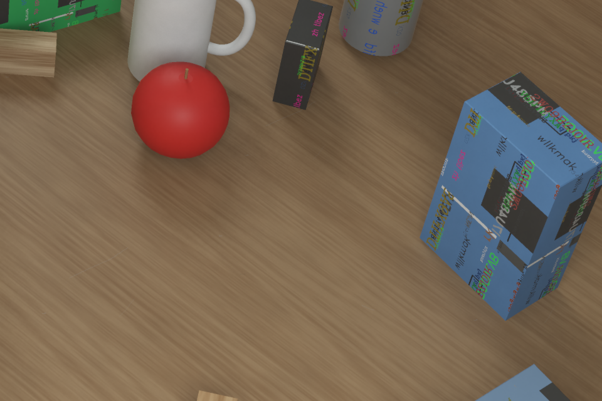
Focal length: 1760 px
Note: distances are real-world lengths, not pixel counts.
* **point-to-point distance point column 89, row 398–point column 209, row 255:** 0.6 ft
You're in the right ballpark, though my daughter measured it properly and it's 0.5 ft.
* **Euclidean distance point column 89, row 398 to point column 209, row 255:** 0.5 ft
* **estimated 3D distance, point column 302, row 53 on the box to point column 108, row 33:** 0.6 ft
